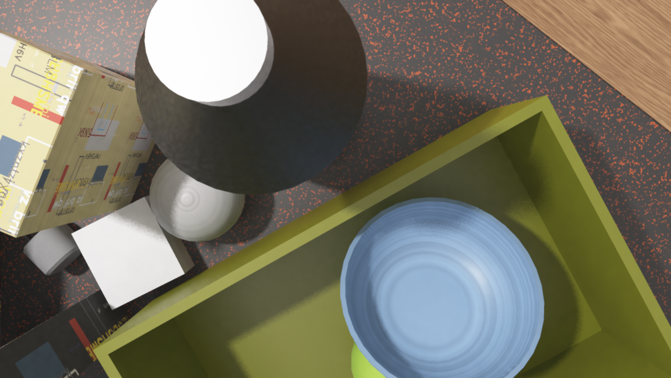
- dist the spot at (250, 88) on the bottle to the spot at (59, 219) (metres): 0.24
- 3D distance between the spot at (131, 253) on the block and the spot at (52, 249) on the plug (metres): 0.06
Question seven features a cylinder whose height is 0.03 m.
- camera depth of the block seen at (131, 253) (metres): 0.43
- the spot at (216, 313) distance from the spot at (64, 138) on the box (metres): 0.21
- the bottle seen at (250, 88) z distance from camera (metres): 0.15
